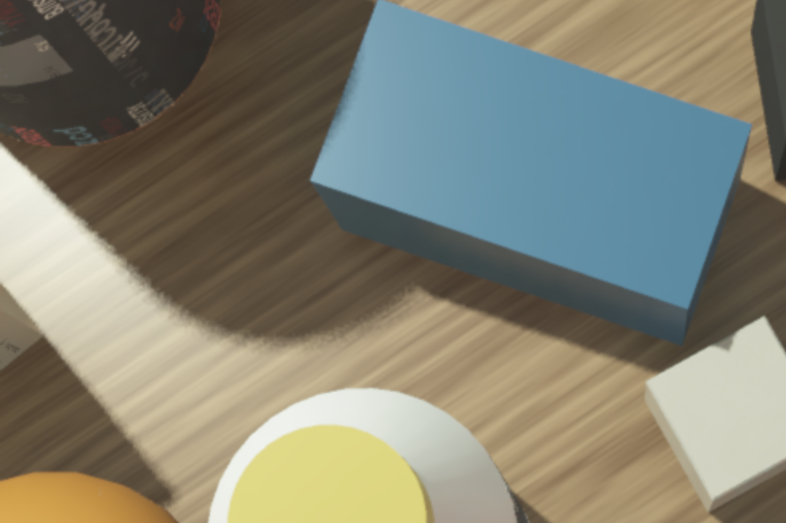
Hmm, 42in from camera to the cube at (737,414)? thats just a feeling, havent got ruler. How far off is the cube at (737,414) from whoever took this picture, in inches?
15.5in
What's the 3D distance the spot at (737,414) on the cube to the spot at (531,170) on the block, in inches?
2.5in
